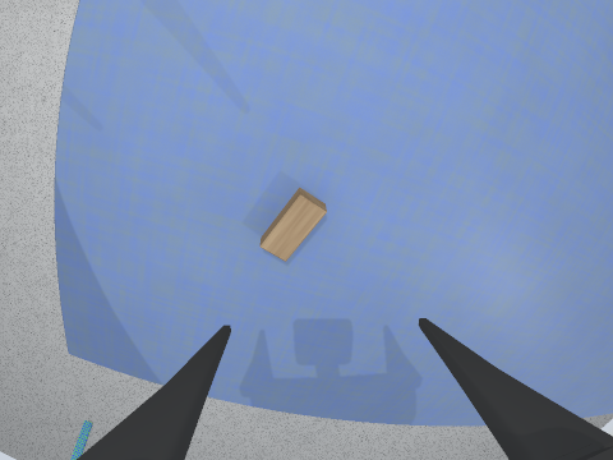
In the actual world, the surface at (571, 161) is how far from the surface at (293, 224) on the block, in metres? Approx. 0.2 m
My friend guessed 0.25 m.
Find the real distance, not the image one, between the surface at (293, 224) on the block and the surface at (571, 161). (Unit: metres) Approx. 0.2 m
